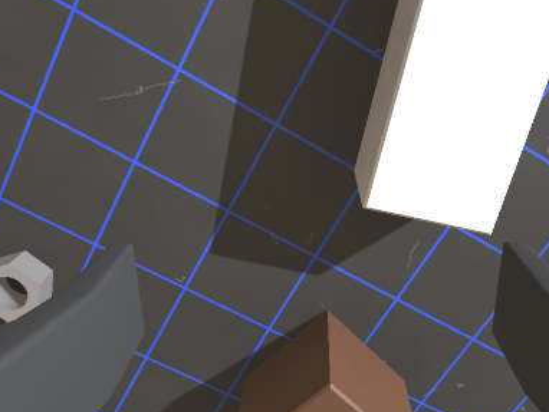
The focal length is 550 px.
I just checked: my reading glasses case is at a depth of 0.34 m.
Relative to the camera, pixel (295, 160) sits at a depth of 0.233 m.
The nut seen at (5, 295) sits 0.258 m from the camera.
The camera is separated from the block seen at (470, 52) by 0.168 m.
